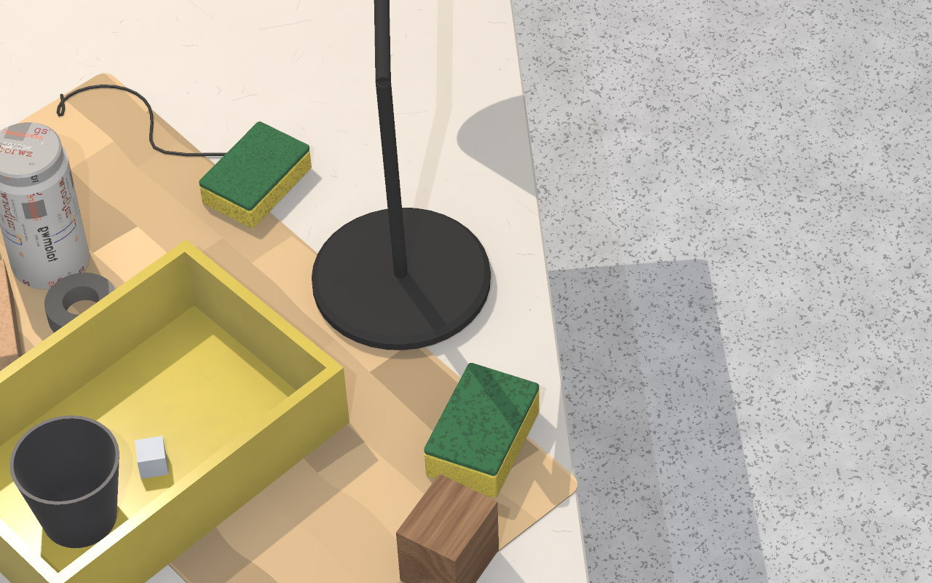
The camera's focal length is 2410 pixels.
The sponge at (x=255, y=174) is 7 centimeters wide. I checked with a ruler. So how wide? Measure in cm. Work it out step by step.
Actual size ≈ 7.0 cm (as stated)
So the width is 7.0 cm.
